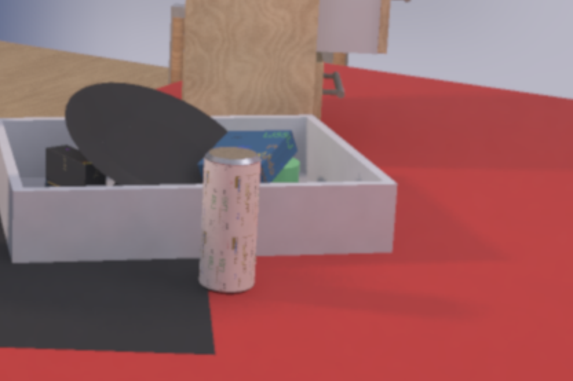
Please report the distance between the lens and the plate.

Approx. 1.55 m.

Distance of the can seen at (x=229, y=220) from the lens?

Approx. 1.29 m.

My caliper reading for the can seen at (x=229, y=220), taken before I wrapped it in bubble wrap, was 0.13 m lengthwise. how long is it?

0.13 m.

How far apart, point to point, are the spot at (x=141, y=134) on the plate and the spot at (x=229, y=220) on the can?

Approx. 0.26 m.

